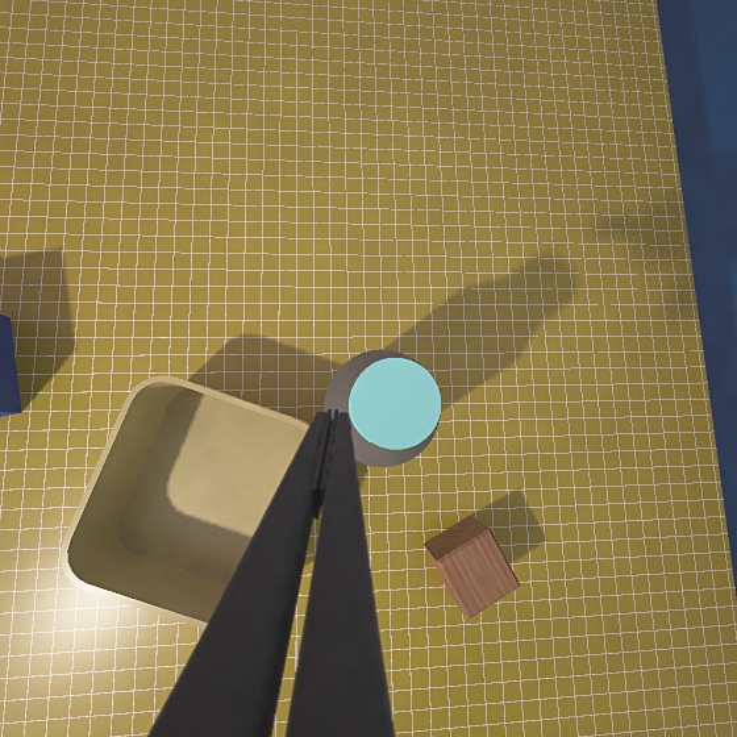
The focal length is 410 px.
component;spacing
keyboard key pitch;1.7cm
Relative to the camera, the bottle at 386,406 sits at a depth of 13.3cm.
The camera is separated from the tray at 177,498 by 22.6cm.
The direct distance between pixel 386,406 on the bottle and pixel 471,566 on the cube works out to 12.4cm.
